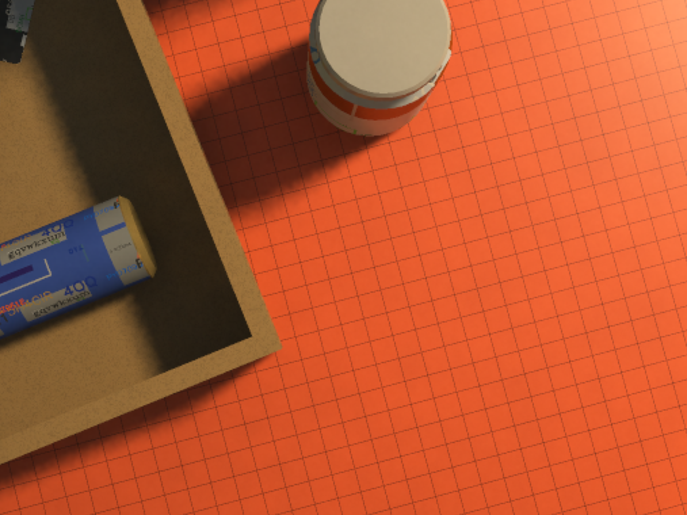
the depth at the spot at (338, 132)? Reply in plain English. Around 82.6 cm.
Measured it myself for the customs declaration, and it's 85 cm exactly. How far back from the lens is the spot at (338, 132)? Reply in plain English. It's 85 cm.
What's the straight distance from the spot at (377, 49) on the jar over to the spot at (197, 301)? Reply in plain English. Straight line: 21.7 cm.
